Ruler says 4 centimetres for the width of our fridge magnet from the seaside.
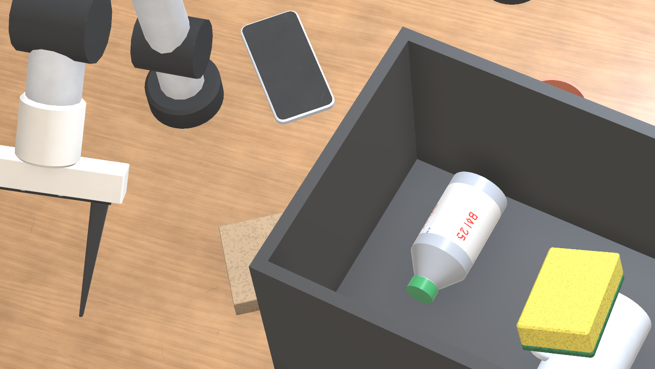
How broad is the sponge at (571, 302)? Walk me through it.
Depth ≈ 167.2 cm
Opposite edges: (532, 286), (609, 316)
Apparent size = sqrt((609 - 532)^2 + (316 - 286)^2) = 83 px
Focal length ≈ 1770 px
Physical size = depth * apparent size / focal length = 167.2 * 83 / 1770 = 7.8 cm
